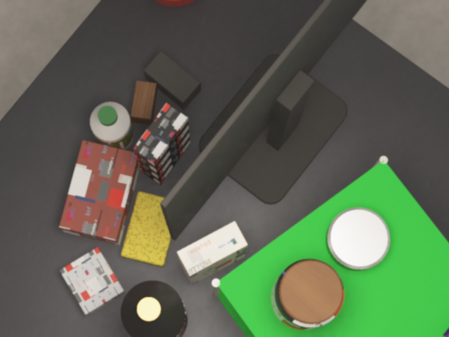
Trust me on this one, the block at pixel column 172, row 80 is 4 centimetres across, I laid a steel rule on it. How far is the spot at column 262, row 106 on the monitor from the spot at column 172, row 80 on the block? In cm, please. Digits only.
27
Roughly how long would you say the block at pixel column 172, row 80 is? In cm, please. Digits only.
7
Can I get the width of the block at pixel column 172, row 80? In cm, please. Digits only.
4
